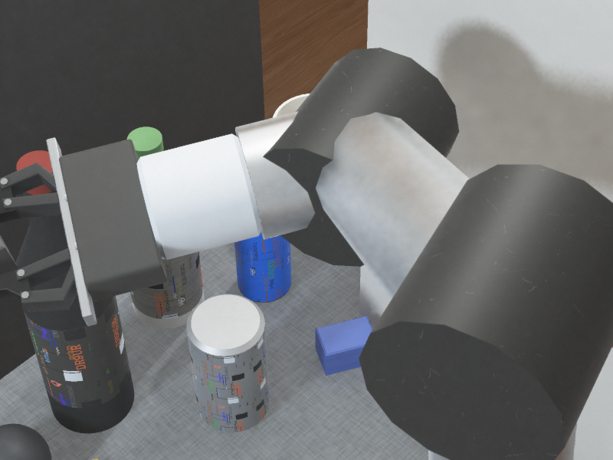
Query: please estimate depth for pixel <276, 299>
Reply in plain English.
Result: Depth: 1226 mm.
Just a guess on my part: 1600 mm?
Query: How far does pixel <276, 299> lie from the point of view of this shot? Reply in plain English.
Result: Estimated at 1226 mm.
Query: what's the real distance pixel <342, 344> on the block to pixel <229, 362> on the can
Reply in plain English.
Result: Somewhere around 143 mm.
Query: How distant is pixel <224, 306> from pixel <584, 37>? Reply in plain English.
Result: Close to 405 mm.
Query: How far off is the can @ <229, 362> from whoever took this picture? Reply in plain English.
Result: Roughly 1048 mm from the viewpoint.
